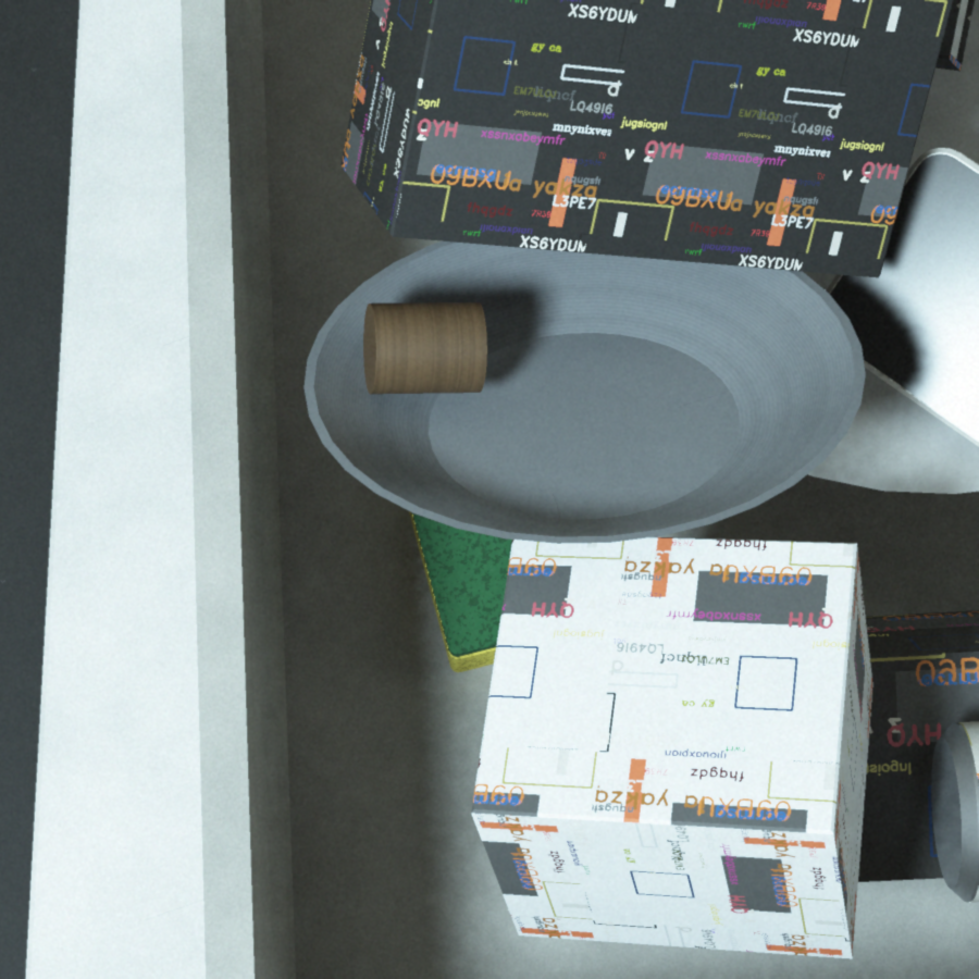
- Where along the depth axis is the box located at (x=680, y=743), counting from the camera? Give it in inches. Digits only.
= 30.4
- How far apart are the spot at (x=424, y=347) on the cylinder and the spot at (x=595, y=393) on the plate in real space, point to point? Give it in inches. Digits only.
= 2.4
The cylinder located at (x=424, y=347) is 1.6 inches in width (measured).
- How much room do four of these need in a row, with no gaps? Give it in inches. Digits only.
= 6.4
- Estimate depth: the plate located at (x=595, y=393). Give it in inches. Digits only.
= 37.8
